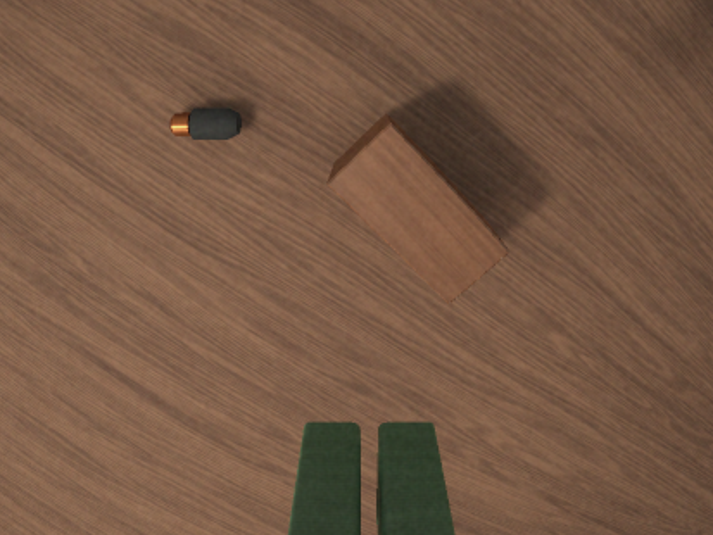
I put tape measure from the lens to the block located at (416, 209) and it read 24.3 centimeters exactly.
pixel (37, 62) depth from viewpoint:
27.3 centimeters
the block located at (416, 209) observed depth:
24.3 centimeters
